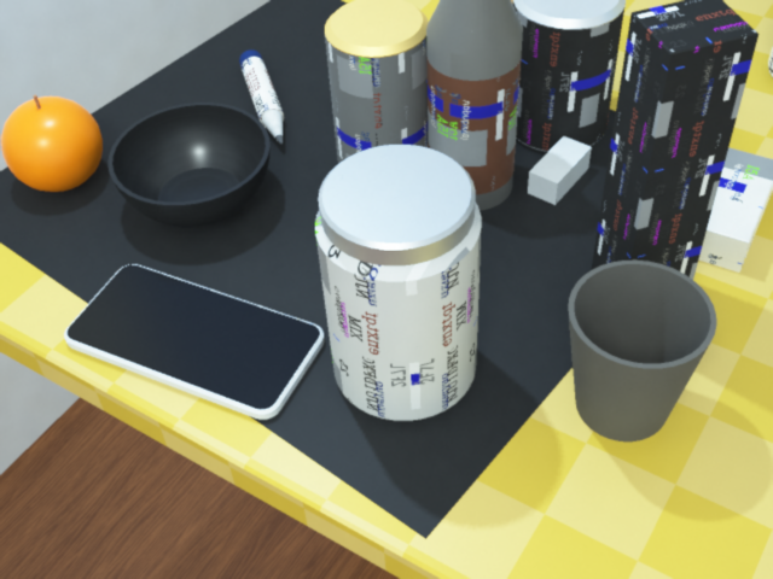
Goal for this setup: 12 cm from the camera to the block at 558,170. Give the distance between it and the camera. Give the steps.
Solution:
True span ≈ 2.8 cm
Opposite edges: (545, 156), (574, 183)
Span in pixels = sqrt((574 - 545)^2 + (183 - 156)^2) = 40 px
Focal length ≈ 990 px
Depth = focal length * true span / span in pixels = 990 * 2.8 / 40 = 69.3 cm
